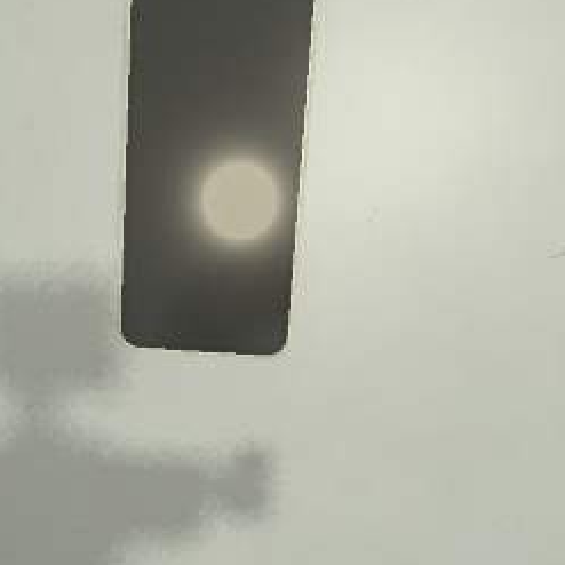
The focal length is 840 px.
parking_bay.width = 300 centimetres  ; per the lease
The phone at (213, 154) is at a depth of 31.9 centimetres.
